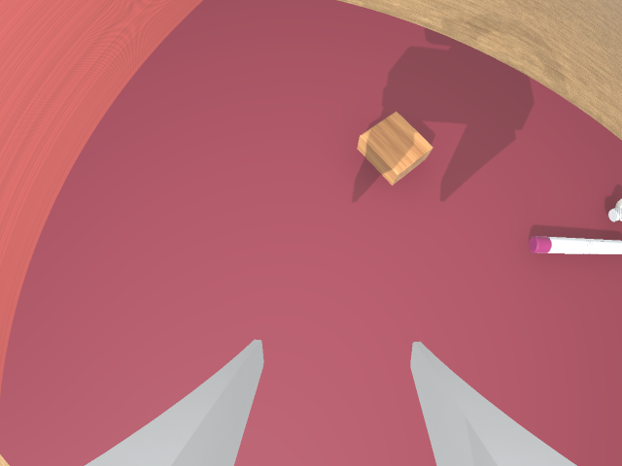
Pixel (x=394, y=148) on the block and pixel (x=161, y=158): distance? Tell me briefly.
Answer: Just about 176 millimetres.
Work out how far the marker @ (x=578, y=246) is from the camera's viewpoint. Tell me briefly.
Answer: Estimated at 181 millimetres.
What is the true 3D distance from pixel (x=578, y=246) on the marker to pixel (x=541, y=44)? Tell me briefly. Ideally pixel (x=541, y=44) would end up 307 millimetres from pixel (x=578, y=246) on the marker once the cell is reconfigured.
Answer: Around 1737 millimetres, point to point.
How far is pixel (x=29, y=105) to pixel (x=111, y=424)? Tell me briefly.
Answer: Close to 285 millimetres.
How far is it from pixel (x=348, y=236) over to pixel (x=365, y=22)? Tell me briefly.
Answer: Just about 215 millimetres.
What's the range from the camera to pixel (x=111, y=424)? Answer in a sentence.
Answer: The camera is 176 millimetres from pixel (x=111, y=424).
